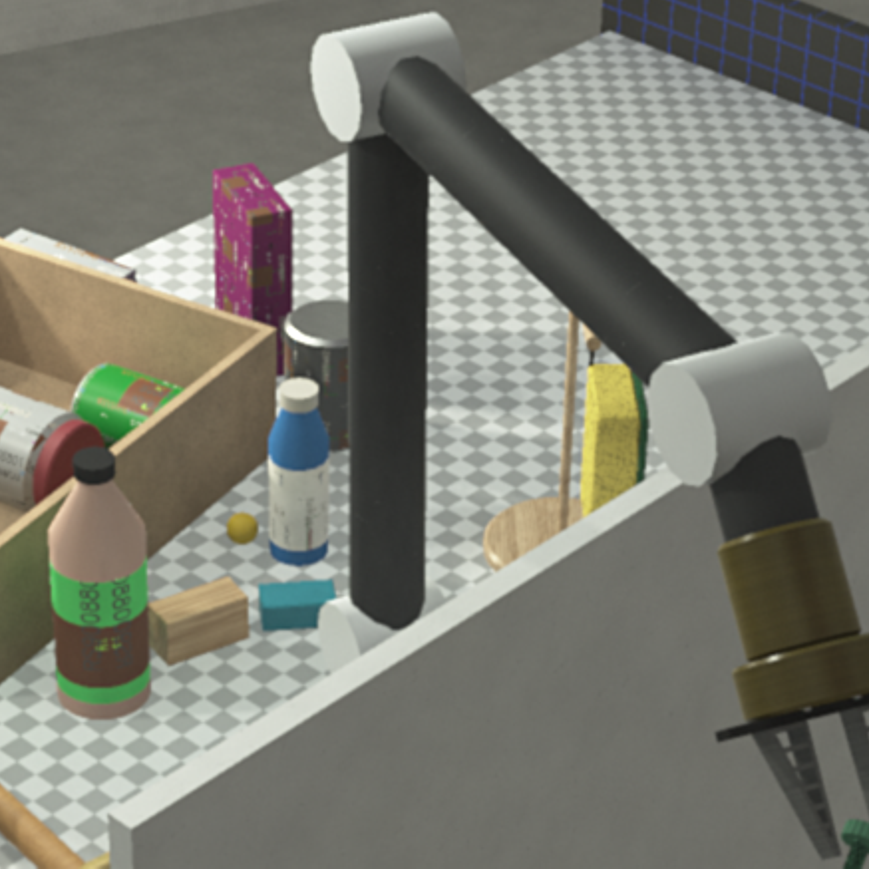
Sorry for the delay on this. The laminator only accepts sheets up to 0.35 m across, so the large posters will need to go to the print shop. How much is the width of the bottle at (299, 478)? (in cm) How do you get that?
Depth ≈ 229.3 cm
Endpoints: (269, 472), (327, 472)
Size in pixels = 327 - 269 = 58 px
Focal length ≈ 2940 px
Actual size = depth · size in pixels / focal length = 229.3 · 58 / 2940 = 4.5 cm
